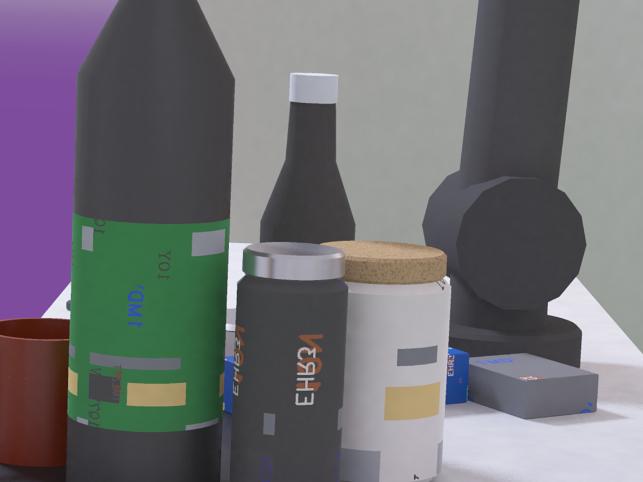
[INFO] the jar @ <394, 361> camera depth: 111 cm
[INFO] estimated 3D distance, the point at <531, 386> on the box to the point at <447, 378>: 6 cm
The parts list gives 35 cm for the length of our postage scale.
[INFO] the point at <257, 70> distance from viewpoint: 609 cm
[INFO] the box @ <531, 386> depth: 133 cm
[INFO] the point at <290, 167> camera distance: 121 cm
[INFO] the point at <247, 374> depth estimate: 106 cm
